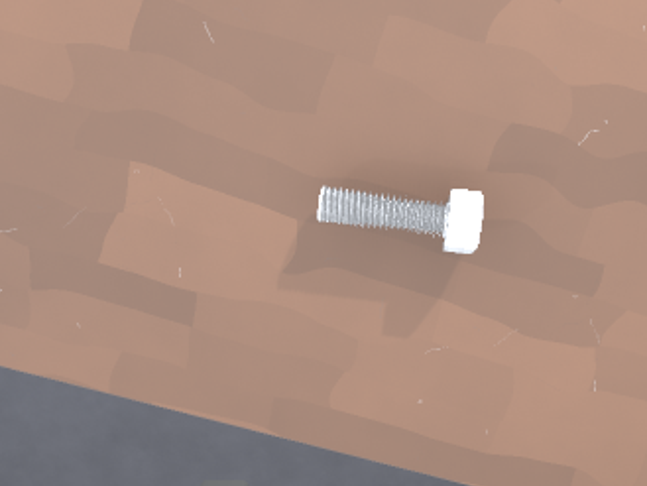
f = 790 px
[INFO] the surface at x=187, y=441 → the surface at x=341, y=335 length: 40.4 in
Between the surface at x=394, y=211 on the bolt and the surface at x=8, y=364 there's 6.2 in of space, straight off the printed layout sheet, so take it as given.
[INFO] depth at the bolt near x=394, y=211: 9.8 in
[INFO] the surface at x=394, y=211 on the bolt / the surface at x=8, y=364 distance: 6.2 in
